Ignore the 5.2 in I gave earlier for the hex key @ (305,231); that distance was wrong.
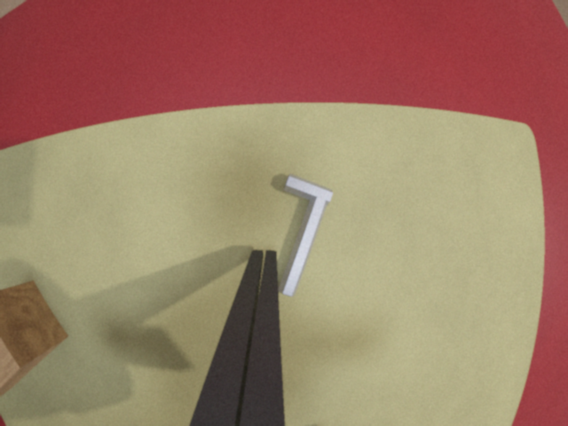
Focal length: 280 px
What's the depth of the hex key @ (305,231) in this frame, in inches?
4.4 in.
